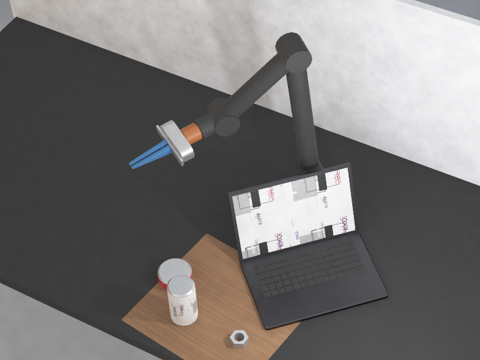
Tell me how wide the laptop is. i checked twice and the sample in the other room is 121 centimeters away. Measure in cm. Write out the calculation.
Distance ≈ 290.3 cm
Edge pixels: (240, 263), (358, 231)
Size in the image = √((358 - 240)² + (263 - 231)²) = 122 px
Focal length ≈ 1150 px
Actual size = distance · size in the image / focal length = 290.3 · 122 / 1150 = 30.8 cm
